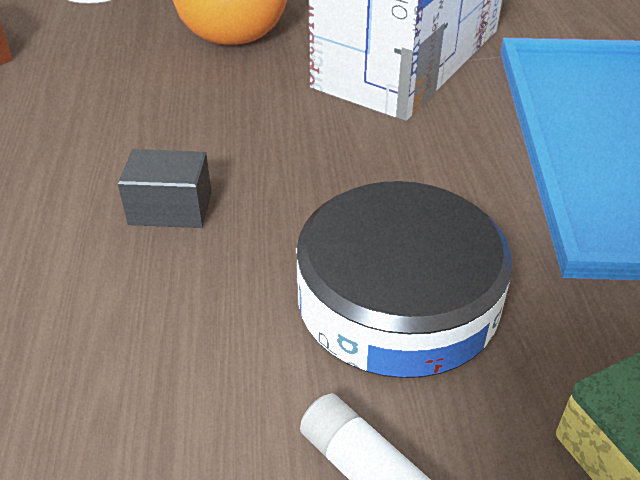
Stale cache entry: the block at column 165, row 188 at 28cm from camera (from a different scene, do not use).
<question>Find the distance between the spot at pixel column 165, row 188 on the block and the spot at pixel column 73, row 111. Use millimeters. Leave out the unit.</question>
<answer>125</answer>
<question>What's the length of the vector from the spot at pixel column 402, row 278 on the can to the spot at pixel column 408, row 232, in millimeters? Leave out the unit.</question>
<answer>26</answer>
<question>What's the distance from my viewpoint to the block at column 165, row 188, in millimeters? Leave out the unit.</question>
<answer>328</answer>
